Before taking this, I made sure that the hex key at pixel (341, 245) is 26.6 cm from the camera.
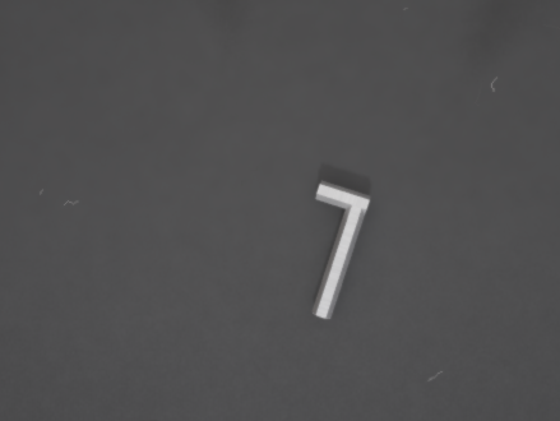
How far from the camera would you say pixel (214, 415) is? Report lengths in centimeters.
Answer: 27.4
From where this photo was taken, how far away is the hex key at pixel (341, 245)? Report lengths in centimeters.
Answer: 26.6
